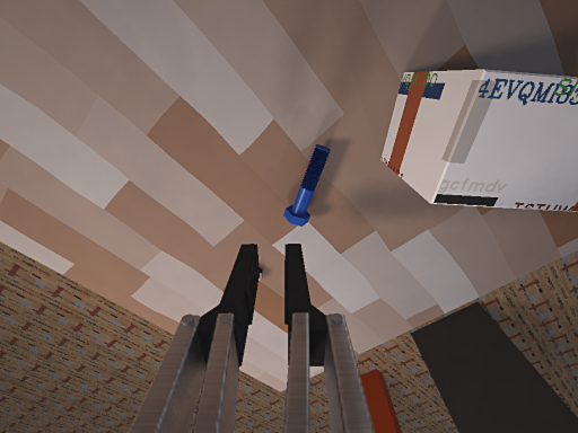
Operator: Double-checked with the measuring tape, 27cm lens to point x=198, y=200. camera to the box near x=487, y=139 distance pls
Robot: approximately 14.2cm
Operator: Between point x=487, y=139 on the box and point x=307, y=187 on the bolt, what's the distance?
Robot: approximately 14.2cm
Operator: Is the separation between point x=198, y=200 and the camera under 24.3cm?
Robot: nope
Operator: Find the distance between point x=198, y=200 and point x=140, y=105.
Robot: approximately 10.2cm
